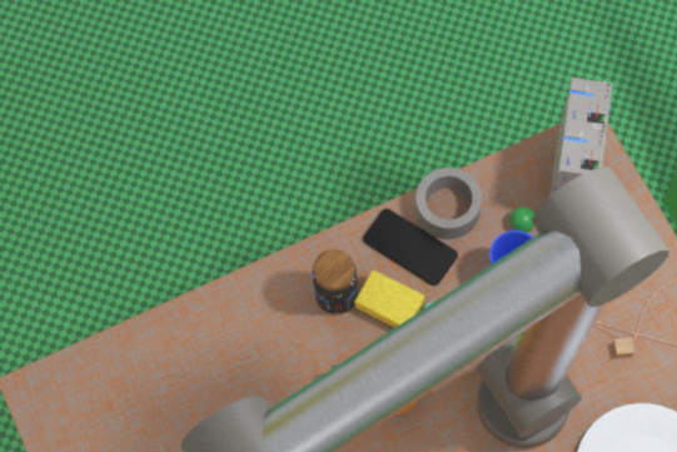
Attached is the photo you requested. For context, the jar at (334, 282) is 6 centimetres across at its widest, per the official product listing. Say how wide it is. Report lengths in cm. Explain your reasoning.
Actual size ≈ 6.0 cm (your figure)
So the width is 6.0 cm.
